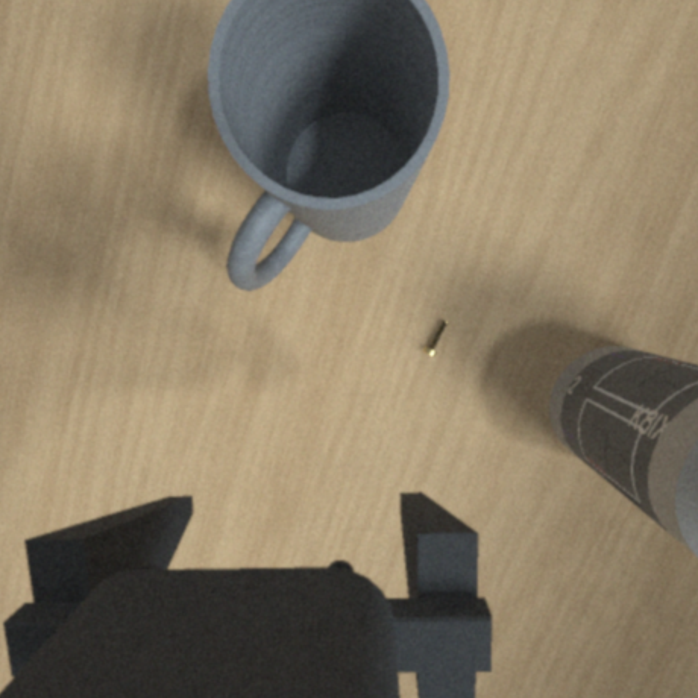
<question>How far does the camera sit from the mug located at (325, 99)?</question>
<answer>about 0.205 metres</answer>
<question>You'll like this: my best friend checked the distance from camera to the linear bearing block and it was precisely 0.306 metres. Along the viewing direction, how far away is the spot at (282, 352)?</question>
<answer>about 0.248 metres</answer>
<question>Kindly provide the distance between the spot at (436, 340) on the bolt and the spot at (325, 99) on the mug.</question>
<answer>about 0.13 metres</answer>
